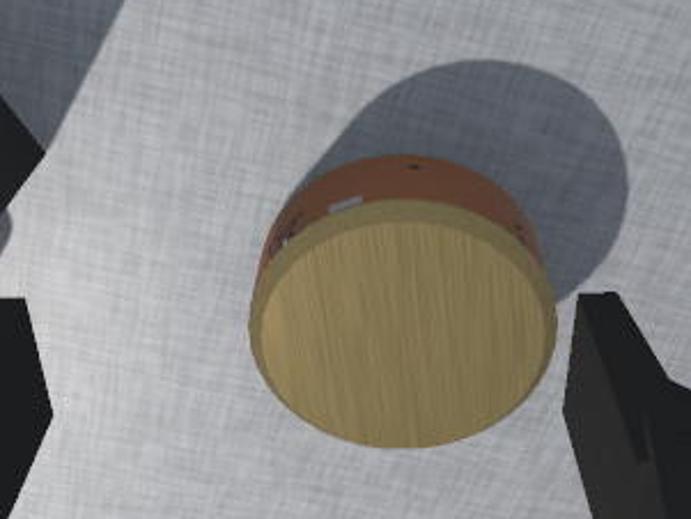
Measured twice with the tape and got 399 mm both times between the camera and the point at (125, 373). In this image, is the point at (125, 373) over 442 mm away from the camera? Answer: no
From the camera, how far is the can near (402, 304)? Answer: 317 mm
